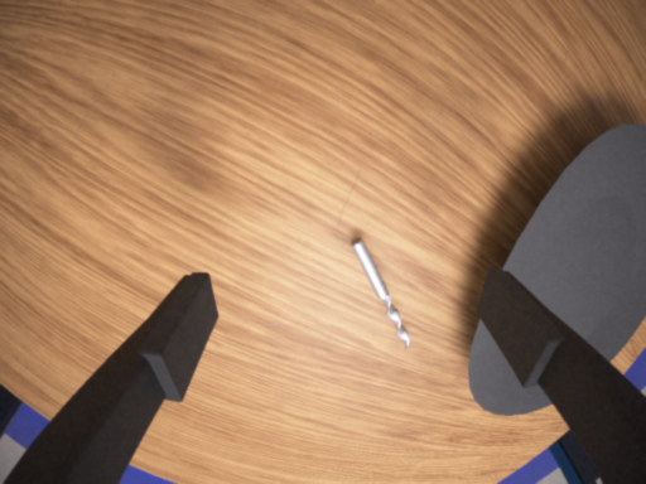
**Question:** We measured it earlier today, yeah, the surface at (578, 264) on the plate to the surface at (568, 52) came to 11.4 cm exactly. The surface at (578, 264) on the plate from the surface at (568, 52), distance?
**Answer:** 11.4 cm

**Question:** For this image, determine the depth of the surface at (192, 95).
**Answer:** 9.2 cm

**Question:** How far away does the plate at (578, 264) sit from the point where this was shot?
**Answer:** 12.8 cm

